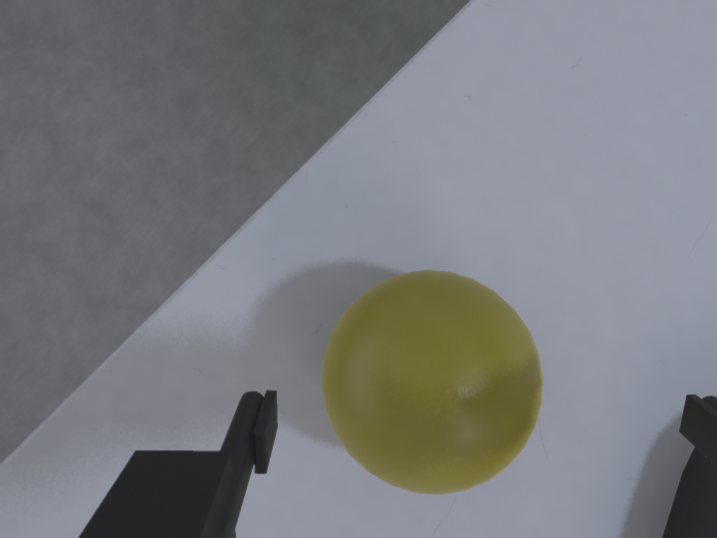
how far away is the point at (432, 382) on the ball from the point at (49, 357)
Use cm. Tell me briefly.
Around 119.5 centimeters, point to point.

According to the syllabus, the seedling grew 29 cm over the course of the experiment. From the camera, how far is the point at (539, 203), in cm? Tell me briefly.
21.8 centimeters.

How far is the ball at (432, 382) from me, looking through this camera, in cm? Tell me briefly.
Its depth is about 14.1 centimeters.

